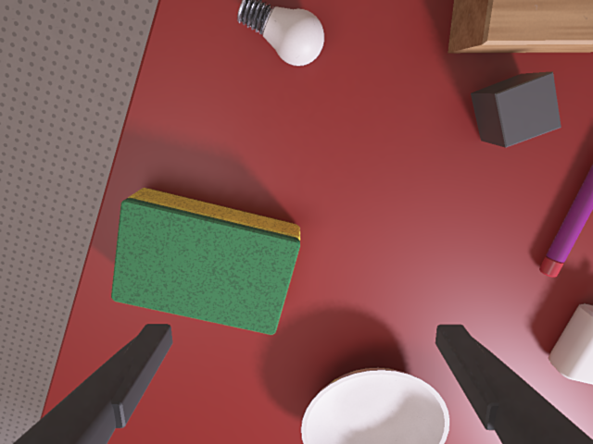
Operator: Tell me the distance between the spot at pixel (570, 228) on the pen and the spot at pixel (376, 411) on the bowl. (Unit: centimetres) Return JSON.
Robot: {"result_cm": 17}
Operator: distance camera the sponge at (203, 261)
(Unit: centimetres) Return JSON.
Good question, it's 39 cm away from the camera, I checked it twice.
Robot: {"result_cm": 39}
